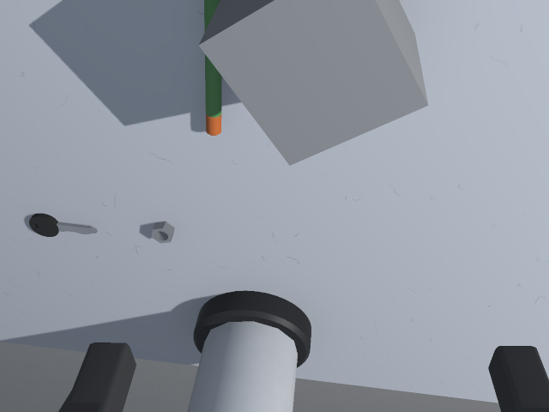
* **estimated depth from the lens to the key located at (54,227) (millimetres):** 354
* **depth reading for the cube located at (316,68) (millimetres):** 189
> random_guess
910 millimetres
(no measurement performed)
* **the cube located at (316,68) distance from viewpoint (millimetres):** 189
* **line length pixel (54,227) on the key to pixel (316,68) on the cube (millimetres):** 239
